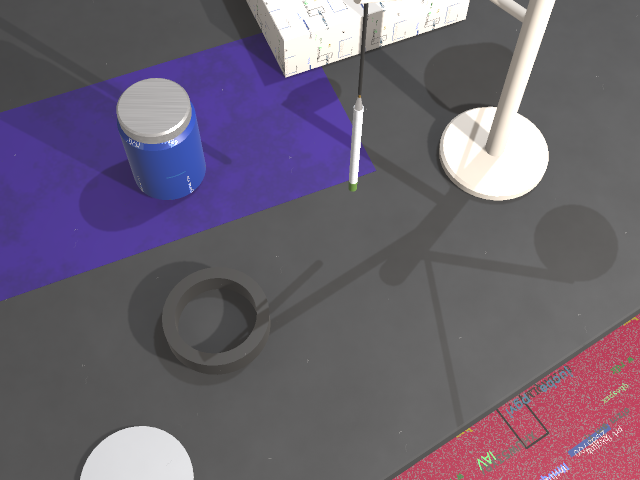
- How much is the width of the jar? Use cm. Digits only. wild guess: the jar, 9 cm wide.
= 7
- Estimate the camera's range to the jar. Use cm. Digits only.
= 79
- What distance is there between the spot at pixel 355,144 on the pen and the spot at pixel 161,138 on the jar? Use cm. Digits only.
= 19
